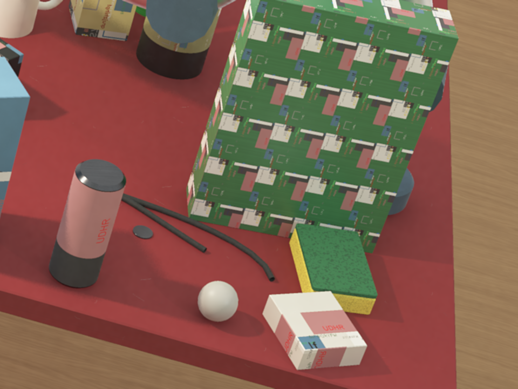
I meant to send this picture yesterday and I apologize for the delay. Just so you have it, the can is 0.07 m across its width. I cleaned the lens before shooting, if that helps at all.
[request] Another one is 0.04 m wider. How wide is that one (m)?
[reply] It works out to 0.11 m.
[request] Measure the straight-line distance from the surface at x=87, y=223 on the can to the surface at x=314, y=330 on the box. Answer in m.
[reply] Straight line: 0.35 m.
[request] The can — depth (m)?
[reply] The camera is 2.42 m from the can.
